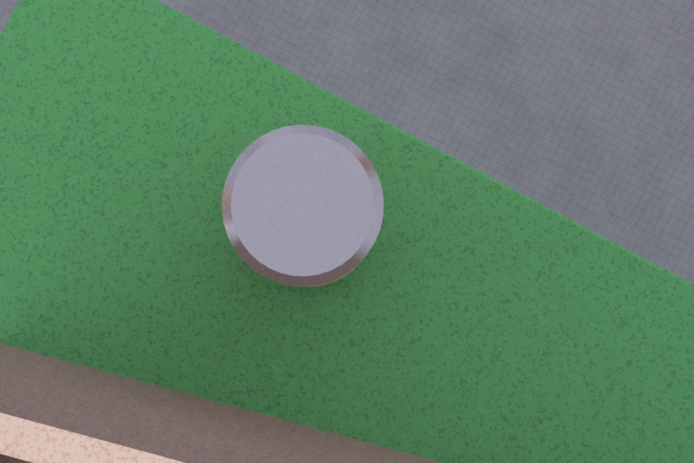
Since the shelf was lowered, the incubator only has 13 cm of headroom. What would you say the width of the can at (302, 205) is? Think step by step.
Depth ≈ 55.8 cm
Edge pixels: (228, 175), (377, 236)
Apparent size = √((377 - 228)² + (236 - 175)²) = 161 px
Focal length ≈ 1380 px
Physical size = depth · apparent size / focal length = 55.8 · 161 / 1380 = 6.5 cm
